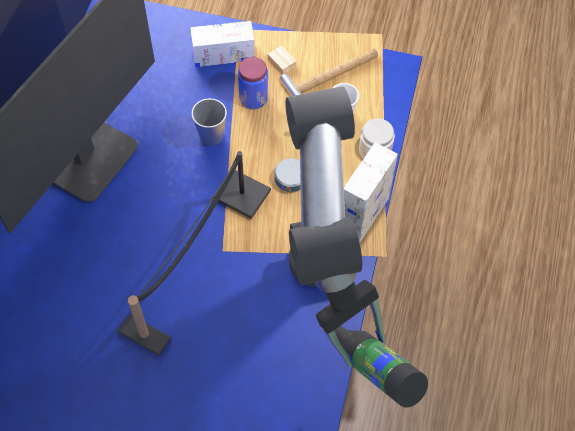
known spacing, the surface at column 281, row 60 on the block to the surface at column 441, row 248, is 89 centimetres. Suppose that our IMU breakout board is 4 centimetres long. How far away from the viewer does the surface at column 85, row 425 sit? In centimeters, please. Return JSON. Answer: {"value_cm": 219}
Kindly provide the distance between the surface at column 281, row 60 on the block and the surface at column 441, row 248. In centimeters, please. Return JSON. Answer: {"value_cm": 89}
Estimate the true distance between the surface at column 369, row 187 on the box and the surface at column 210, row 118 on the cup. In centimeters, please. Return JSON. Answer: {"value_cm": 54}
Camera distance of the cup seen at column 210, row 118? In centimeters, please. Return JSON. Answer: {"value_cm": 255}
